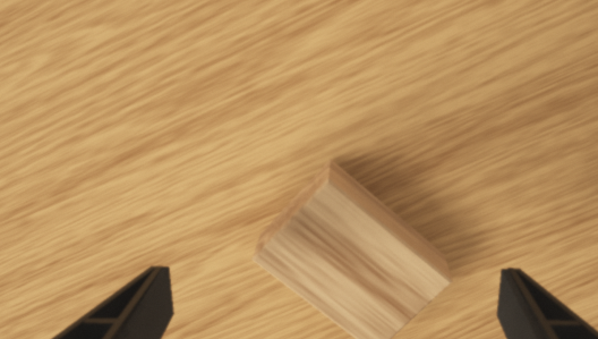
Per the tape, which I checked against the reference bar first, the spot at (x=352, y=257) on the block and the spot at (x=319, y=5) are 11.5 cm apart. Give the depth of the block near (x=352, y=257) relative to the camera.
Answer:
Approximately 25.4 cm.
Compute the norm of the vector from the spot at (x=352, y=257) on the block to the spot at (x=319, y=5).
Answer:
11.5 cm.
